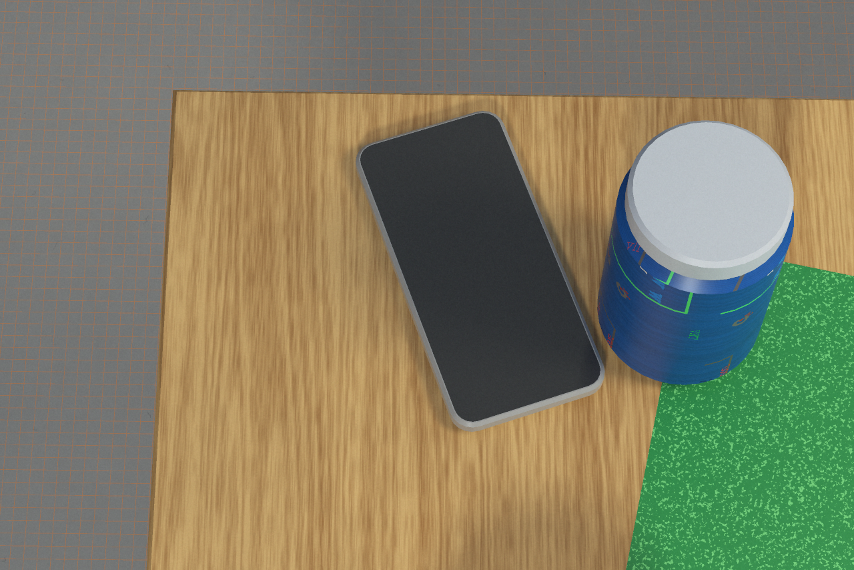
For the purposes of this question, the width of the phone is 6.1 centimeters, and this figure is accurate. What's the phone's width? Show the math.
Real span = 6.1 cm (given)
Answer: 6.1 cm
